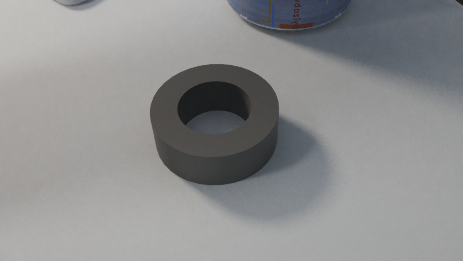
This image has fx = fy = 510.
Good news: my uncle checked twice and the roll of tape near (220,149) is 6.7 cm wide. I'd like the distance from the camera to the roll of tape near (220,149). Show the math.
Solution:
Physical size = 6.7 cm (from the question)
Opposite edges: (151, 124), (277, 124)
Apparent size = 277 − 151 = 126 px
Distance = focal length × physical size ÷ apparent size = 510 × 6.7 ÷ 126 = 27.1 cm
